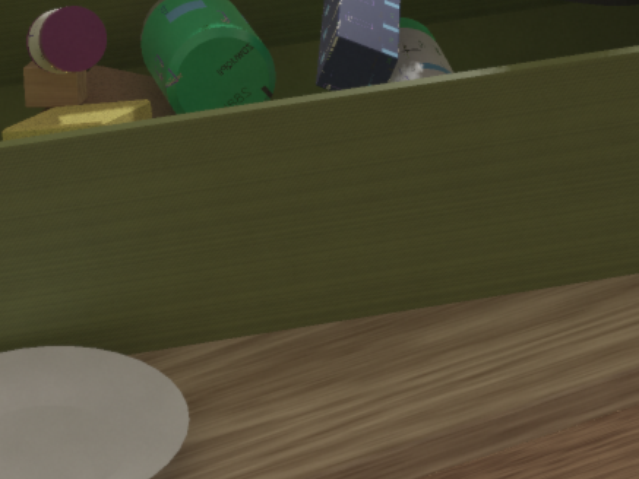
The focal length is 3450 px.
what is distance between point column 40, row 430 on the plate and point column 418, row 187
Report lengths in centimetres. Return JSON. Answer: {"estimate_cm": 30}
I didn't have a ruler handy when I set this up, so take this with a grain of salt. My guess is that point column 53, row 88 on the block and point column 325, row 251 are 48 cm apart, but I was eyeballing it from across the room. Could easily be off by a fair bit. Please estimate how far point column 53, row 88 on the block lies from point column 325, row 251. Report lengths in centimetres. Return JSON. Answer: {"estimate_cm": 33}
